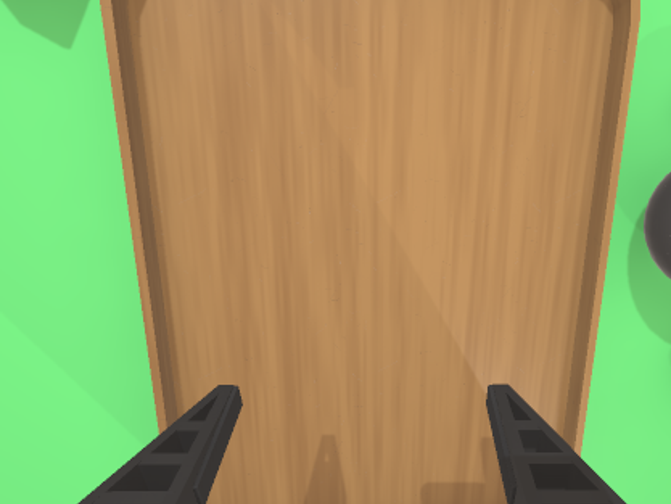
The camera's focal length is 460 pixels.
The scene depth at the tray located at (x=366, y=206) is 8.1 inches.
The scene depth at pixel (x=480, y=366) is 8.8 inches.
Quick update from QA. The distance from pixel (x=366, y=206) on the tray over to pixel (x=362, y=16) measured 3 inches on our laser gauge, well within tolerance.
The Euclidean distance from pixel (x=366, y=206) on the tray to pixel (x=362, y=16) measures 3 inches.
